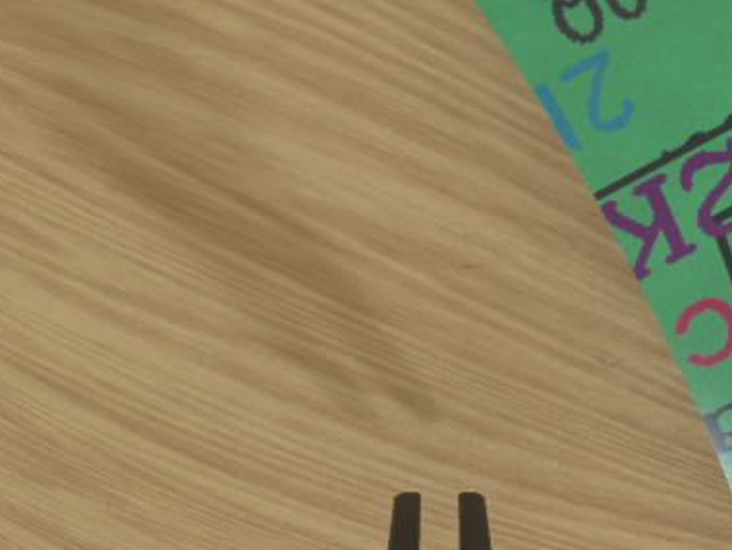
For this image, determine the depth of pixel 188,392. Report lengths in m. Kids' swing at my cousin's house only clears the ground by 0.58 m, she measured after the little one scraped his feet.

It's roughly 0.124 m from the lens.

